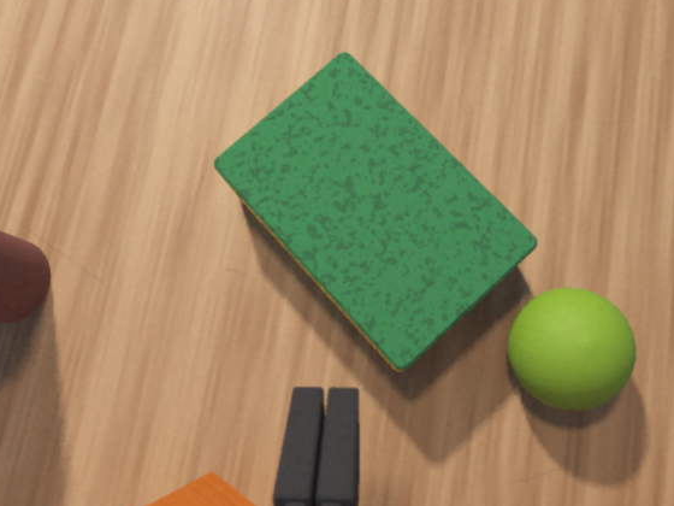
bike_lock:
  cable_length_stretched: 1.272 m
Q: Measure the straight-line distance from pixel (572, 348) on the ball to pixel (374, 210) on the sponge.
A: 0.074 m.
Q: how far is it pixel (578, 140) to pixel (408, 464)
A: 0.138 m.
